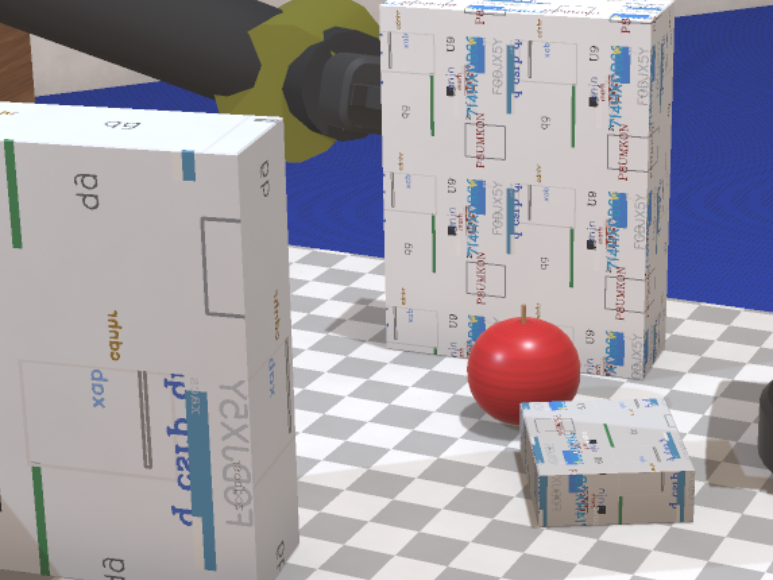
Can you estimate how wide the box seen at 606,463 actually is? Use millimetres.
approximately 82 mm
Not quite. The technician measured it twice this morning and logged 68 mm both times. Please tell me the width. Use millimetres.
68 mm
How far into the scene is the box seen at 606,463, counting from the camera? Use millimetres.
approximately 846 mm
